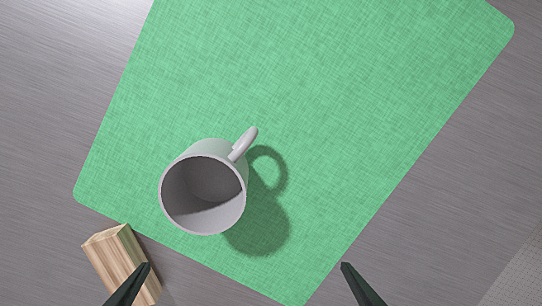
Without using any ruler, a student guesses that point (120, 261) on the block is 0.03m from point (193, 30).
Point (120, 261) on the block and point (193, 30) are 0.28m apart.
